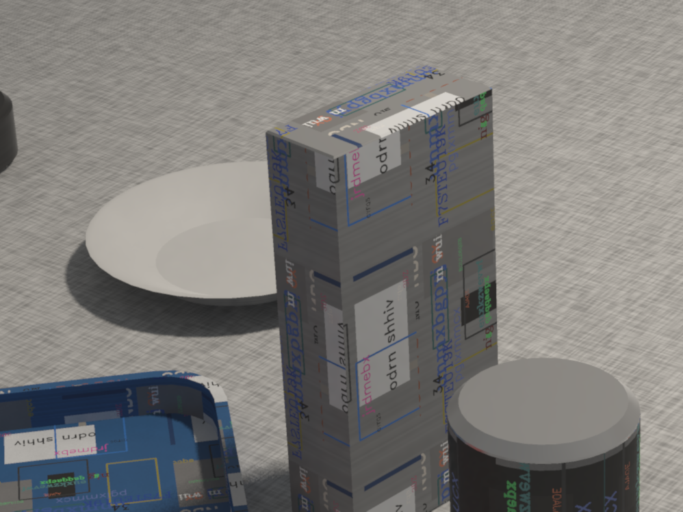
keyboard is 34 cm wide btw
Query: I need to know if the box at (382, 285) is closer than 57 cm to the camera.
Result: No
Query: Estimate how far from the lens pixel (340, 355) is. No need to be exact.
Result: Relative to the camera, pixel (340, 355) sits at a depth of 88 cm.
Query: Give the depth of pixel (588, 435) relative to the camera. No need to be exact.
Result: The distance between the lens and pixel (588, 435) is 76 cm.
